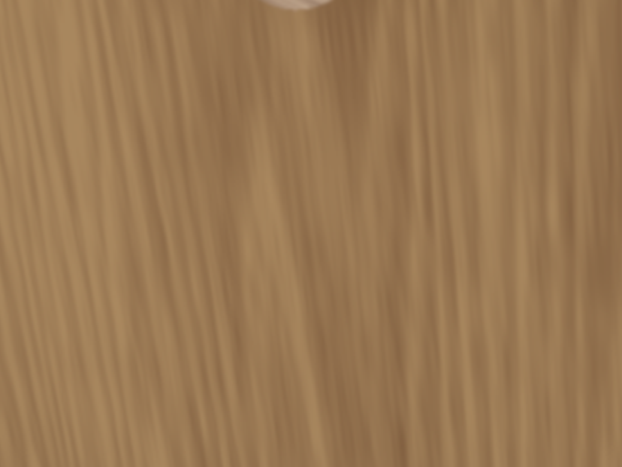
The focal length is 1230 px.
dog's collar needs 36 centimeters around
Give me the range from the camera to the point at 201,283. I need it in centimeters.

33.2 centimeters

